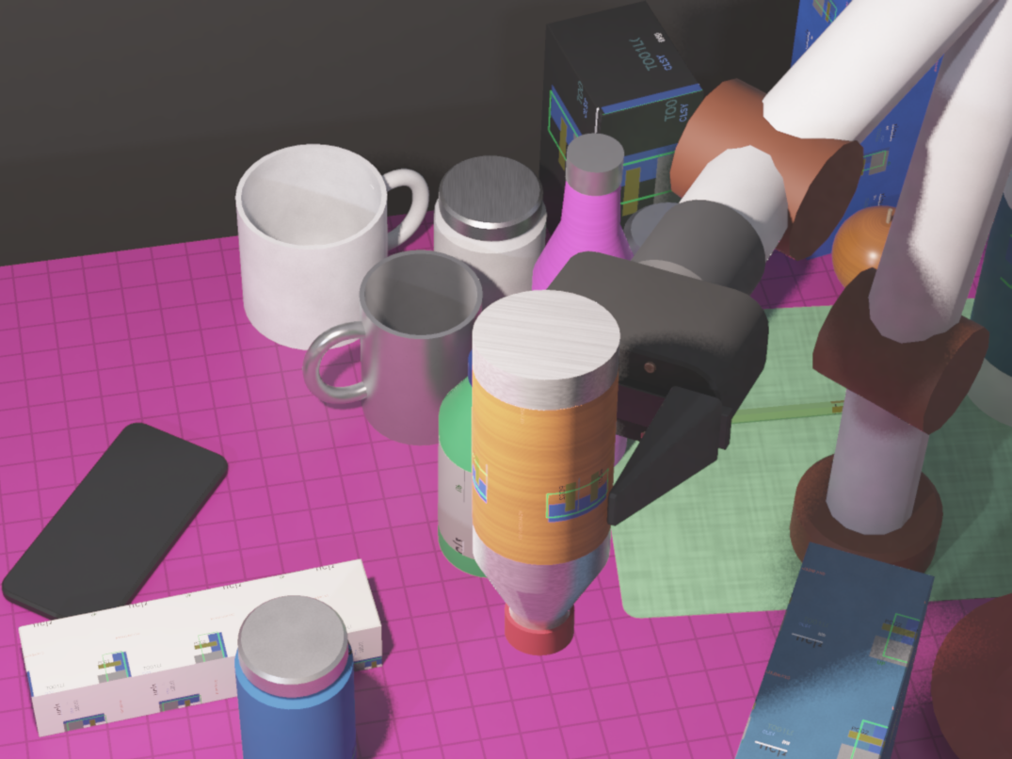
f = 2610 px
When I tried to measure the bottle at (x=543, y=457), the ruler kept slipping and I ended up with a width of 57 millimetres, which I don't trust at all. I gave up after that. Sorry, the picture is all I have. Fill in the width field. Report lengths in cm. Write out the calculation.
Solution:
Depth ≈ 104.9 cm
Edge pixels: (473, 472), (613, 472)
Span in the image = 613 − 473 = 140 px
Actual span = depth × span in the image / focal length = 104.9 × 140 / 2610 = 5.6 cm
